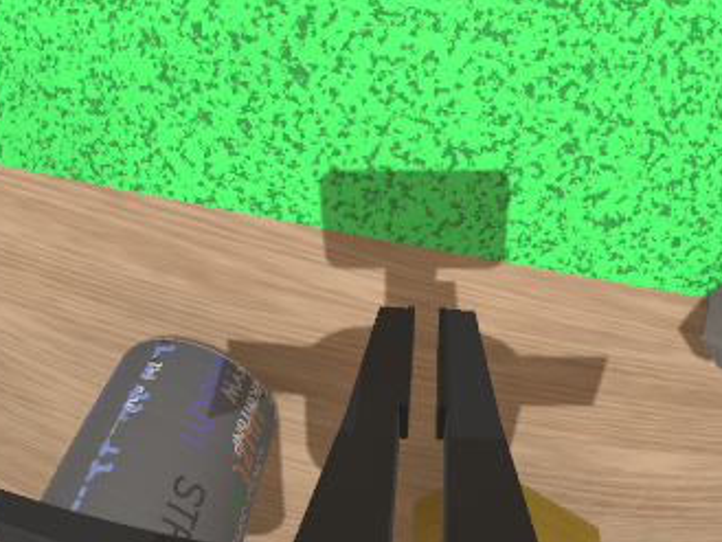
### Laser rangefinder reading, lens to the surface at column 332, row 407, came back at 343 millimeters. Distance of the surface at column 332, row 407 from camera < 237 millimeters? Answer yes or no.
no

